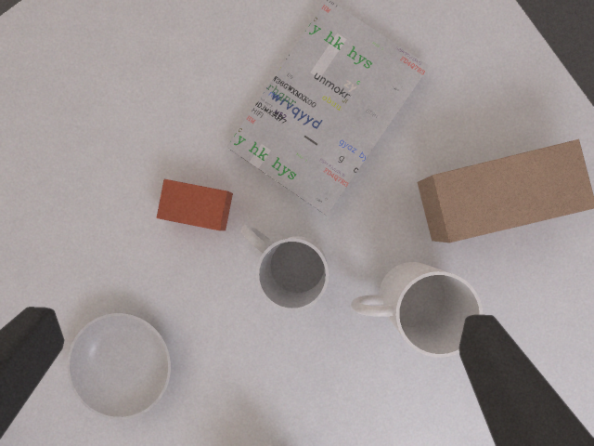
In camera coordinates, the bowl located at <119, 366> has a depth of 0.519 metres.
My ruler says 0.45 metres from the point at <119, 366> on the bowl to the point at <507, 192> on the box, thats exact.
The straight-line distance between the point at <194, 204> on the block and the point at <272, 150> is 0.102 metres.
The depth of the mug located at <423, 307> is 0.48 metres.
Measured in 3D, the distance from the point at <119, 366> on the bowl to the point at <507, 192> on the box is 0.45 metres.
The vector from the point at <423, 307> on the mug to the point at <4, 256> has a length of 0.481 metres.
